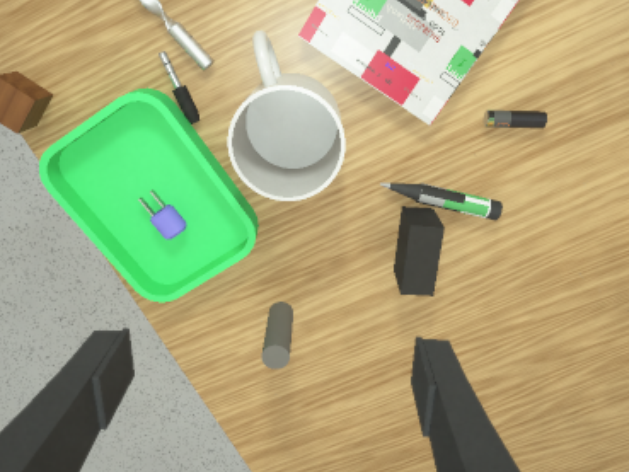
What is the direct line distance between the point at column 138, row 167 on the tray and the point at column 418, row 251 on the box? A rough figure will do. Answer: 10 inches
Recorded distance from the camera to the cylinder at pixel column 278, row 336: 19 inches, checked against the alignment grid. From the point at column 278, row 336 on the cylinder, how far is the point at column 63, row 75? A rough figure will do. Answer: 11 inches
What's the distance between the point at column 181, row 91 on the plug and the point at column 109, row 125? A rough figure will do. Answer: 3 inches
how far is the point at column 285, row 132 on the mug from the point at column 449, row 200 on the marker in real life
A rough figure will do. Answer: 6 inches
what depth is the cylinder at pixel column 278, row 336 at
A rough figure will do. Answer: 19 inches
